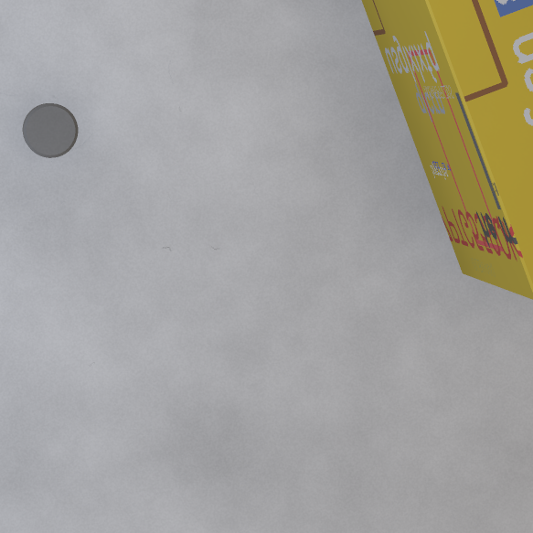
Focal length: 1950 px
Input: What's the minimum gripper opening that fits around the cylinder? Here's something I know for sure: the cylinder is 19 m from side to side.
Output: About 19 mm, going by the photo. Is 19 m a typo?
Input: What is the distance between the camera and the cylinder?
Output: 684 mm
